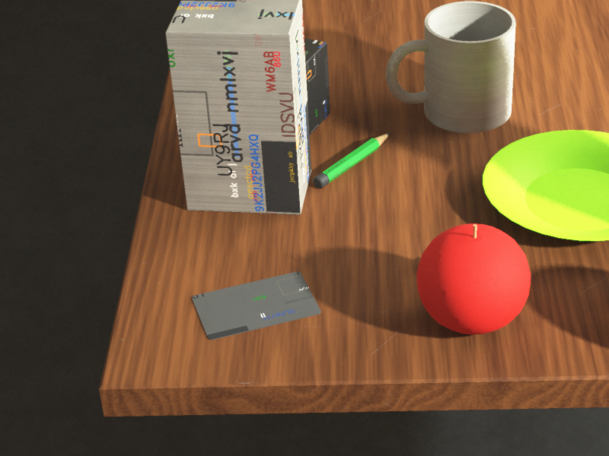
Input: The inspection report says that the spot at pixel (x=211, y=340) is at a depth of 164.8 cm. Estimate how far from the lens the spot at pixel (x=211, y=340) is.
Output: It's 164.8 cm away.
